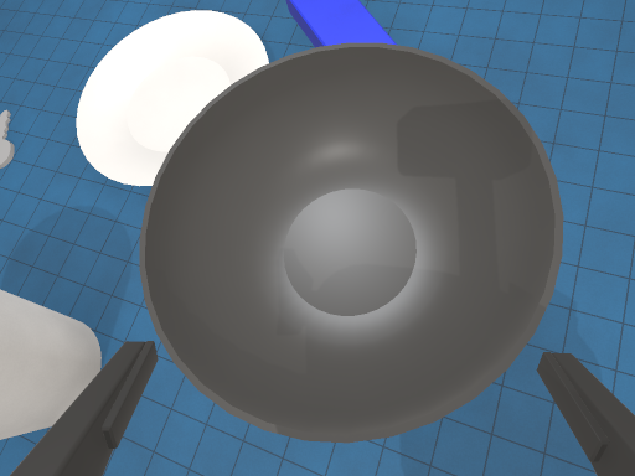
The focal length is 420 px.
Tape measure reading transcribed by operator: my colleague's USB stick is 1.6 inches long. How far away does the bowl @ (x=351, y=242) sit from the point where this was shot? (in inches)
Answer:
9 inches.
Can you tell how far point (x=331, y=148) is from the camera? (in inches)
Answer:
10 inches.
